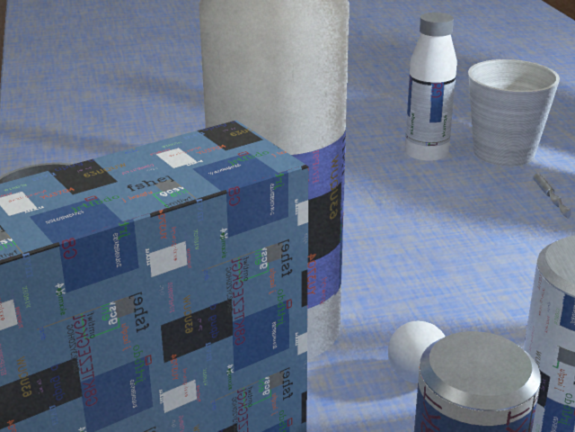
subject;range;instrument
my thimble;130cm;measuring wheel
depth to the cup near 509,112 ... 83.4cm
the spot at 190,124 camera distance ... 95.7cm
